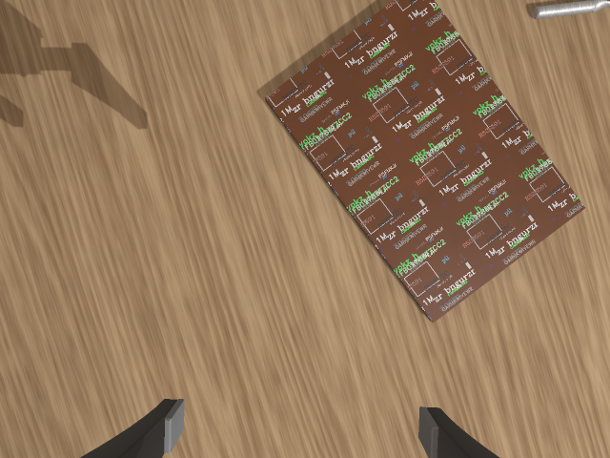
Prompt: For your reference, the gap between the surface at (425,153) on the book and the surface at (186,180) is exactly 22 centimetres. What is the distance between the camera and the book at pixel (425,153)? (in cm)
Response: ~36.3 centimetres

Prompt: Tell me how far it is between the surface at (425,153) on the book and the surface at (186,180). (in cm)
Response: 22 centimetres

